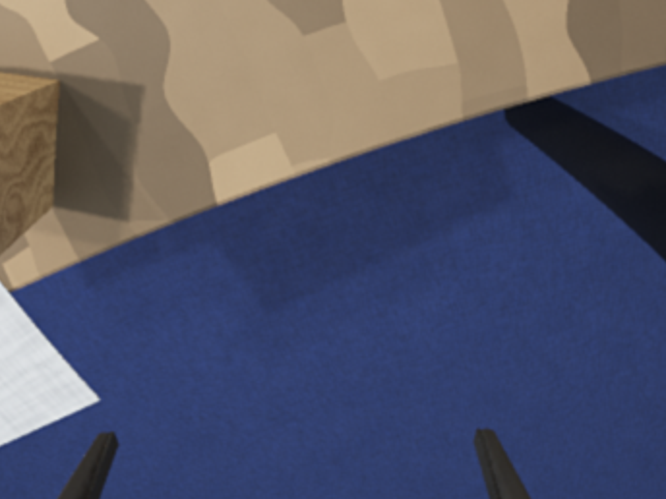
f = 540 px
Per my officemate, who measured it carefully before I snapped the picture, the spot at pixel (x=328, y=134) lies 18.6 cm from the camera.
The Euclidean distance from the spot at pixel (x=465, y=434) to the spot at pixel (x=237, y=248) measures 75.7 cm.
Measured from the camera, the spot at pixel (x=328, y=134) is 18.6 cm away.
